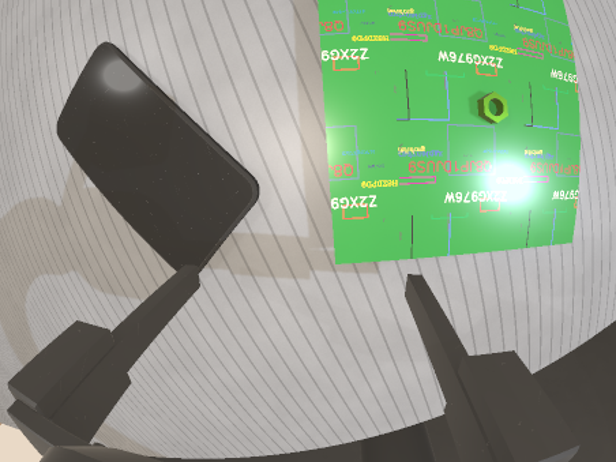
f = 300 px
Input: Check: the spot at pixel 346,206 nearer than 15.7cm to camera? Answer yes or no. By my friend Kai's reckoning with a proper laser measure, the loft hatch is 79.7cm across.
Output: yes
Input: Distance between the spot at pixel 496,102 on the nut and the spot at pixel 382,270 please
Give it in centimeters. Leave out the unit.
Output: 10.6
